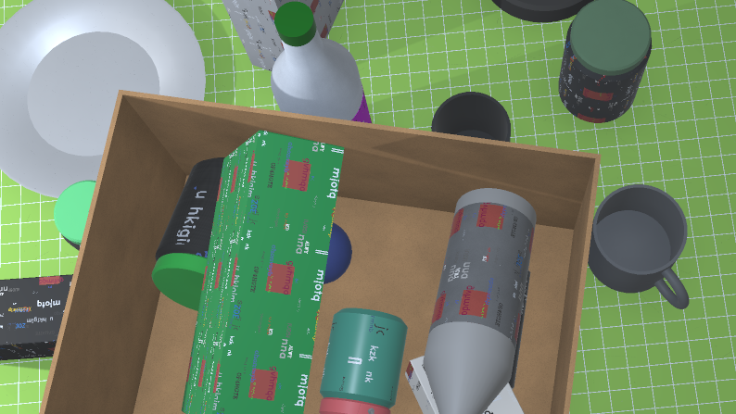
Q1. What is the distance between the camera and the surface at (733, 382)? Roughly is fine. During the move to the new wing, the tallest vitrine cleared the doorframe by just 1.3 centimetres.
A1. Around 106 centimetres.

